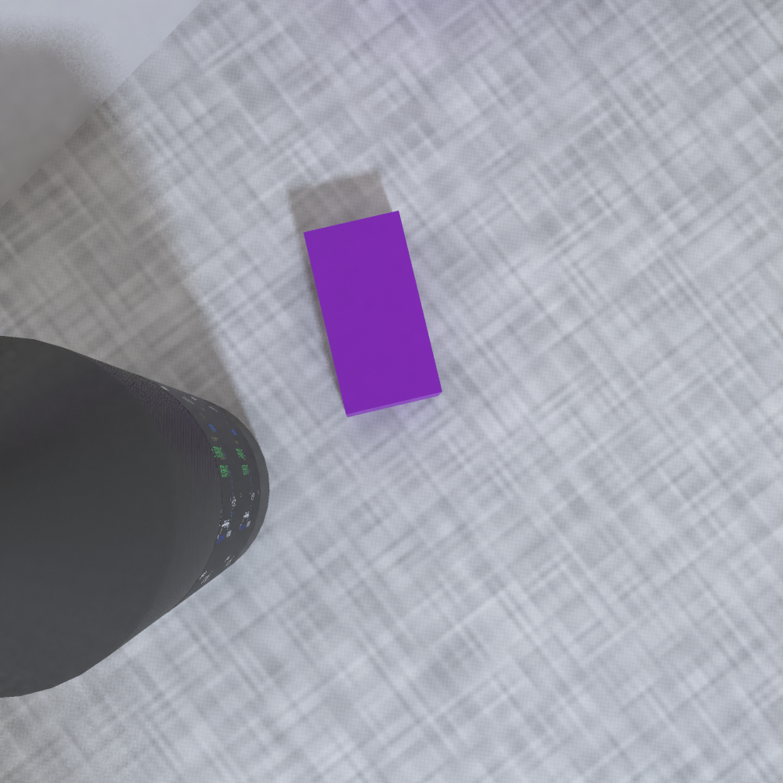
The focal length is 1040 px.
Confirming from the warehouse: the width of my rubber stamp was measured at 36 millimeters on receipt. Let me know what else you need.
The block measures 44 millimeters across.
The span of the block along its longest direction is 85 millimeters.
